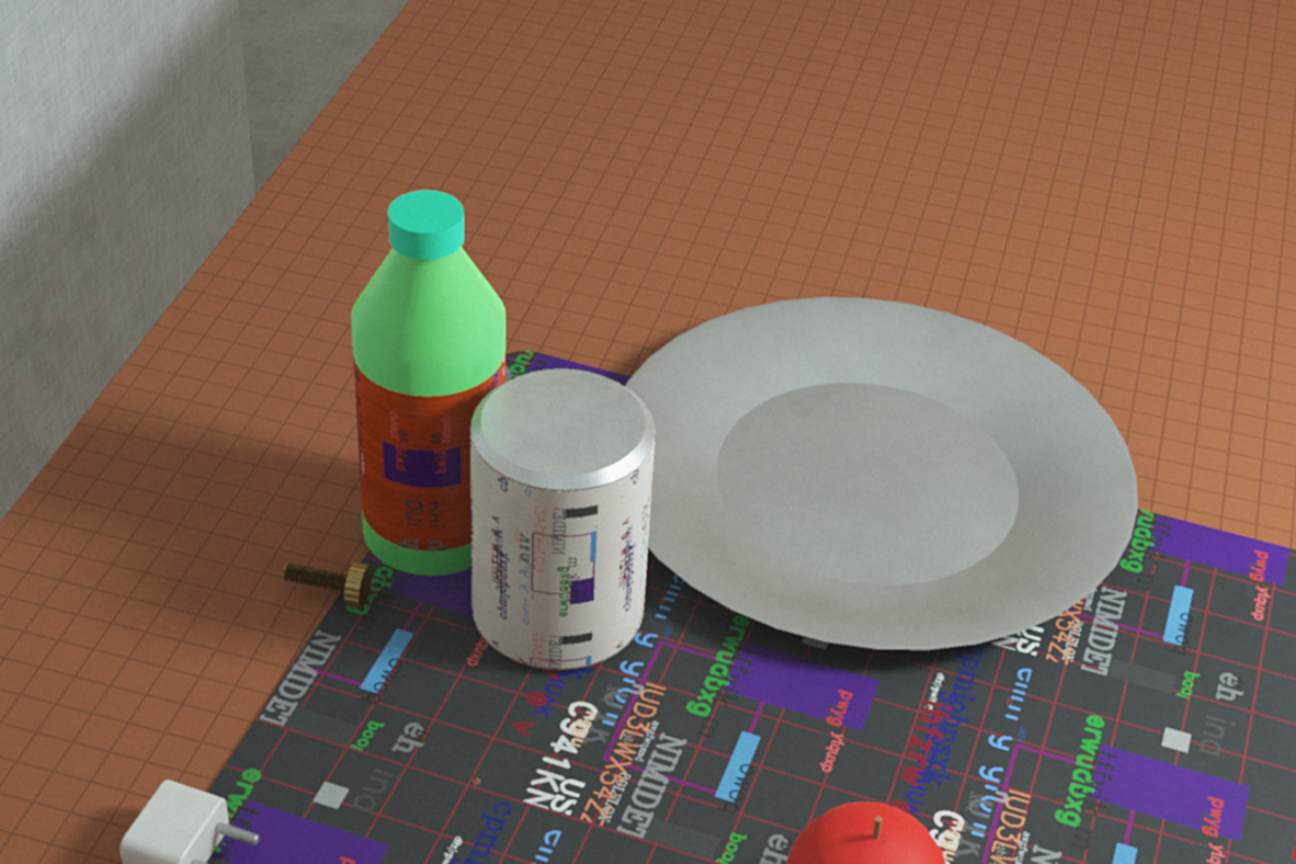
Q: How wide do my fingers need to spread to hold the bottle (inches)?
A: 2.4 inches
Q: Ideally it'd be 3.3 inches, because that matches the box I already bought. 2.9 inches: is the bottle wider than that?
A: no
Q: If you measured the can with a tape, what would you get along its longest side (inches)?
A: 5 inches
